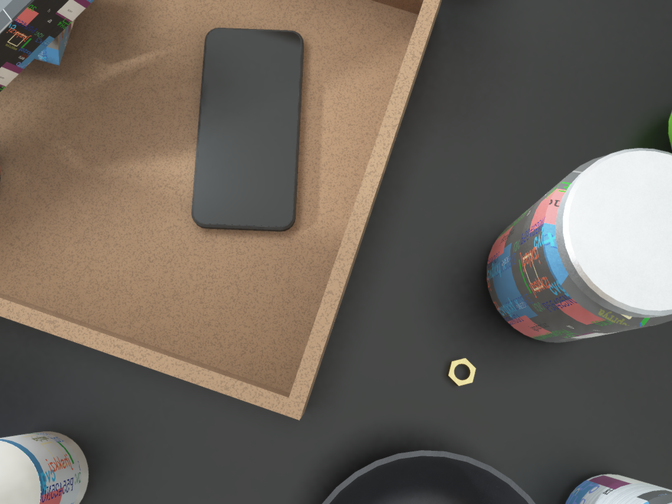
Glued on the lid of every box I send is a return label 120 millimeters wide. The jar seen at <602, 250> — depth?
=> It's 333 millimeters away.
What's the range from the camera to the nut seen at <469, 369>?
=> Roughly 462 millimeters from the viewpoint.
